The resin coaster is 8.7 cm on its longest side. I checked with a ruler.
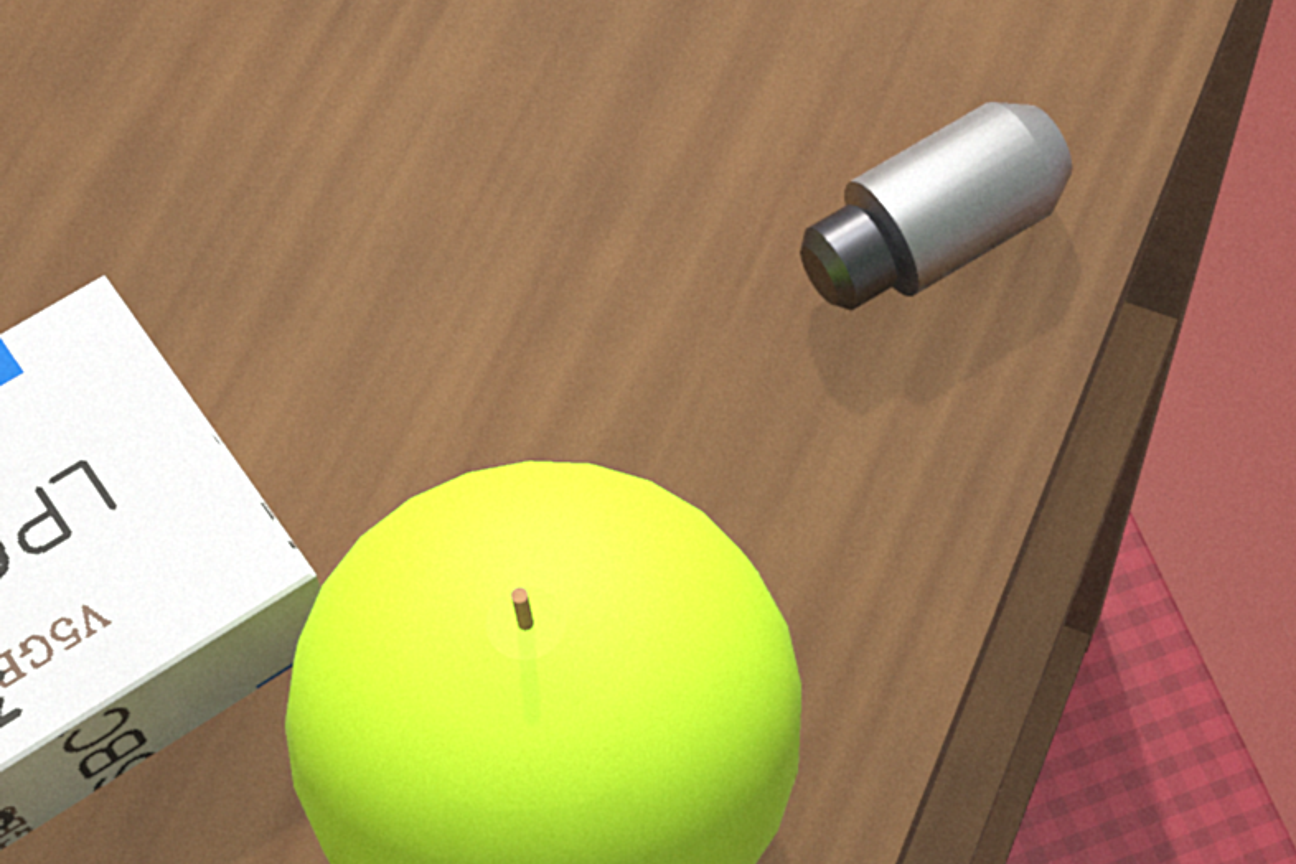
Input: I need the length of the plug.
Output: Around 5.4 cm long.
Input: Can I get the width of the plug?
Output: Probably around 2.3 cm.
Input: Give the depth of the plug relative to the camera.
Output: About 46.6 cm from the camera.
